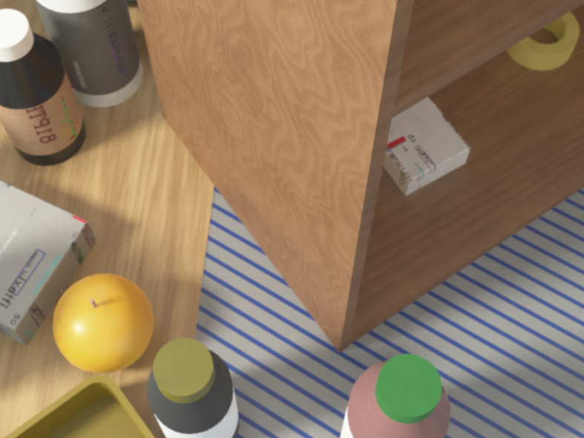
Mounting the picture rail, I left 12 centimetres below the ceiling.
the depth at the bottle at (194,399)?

44 centimetres

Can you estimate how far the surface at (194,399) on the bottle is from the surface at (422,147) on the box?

25 centimetres

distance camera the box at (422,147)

60 centimetres

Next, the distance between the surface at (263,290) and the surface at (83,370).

13 centimetres

